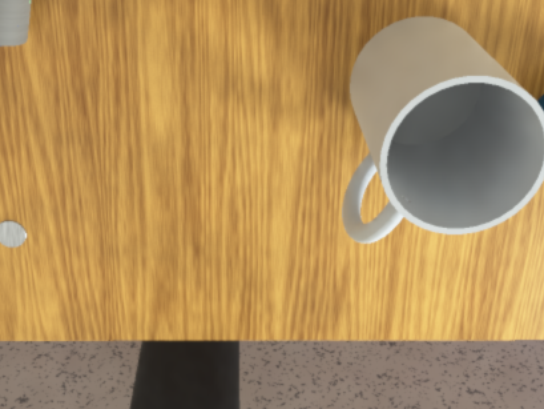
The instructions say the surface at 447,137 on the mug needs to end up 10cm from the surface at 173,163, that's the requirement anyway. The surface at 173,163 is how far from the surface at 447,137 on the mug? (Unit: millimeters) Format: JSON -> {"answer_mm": 158}
